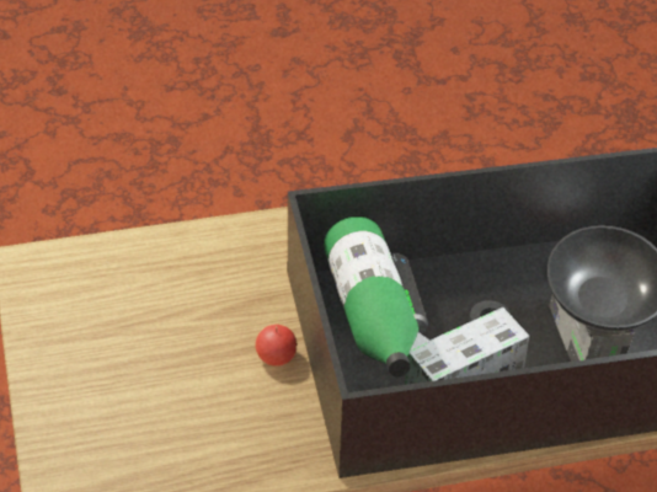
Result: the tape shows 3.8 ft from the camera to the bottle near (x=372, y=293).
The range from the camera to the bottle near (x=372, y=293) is 3.8 ft.
